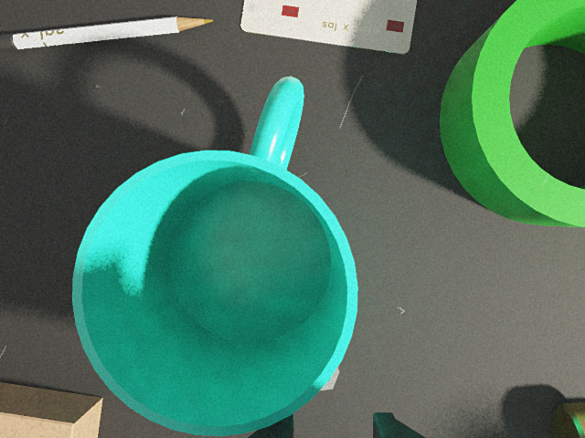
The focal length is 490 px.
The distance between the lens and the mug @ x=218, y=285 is 24.7cm.
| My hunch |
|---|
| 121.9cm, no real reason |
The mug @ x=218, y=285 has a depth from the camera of 24.7cm.
